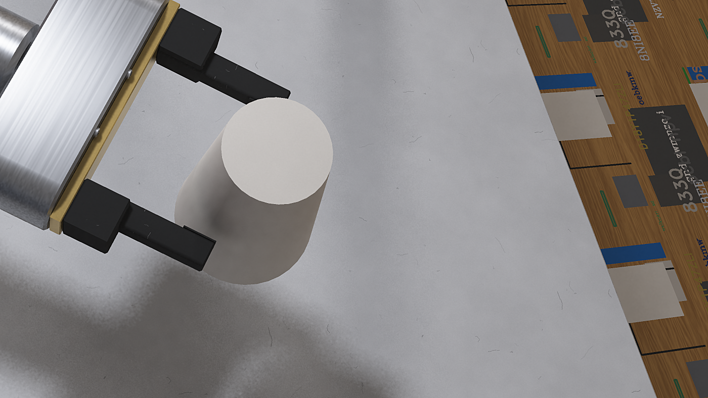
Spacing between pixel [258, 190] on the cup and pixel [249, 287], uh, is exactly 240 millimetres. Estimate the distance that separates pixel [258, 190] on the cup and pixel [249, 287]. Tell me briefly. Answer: From pixel [258, 190] on the cup to pixel [249, 287] it is 240 millimetres.
